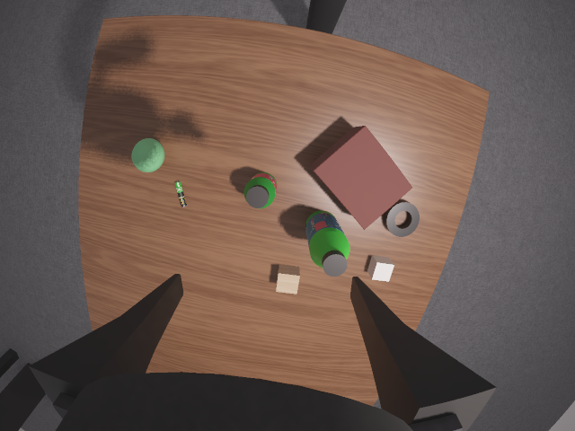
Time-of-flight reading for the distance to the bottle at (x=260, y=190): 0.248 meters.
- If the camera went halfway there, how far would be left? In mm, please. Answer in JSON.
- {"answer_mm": 124}
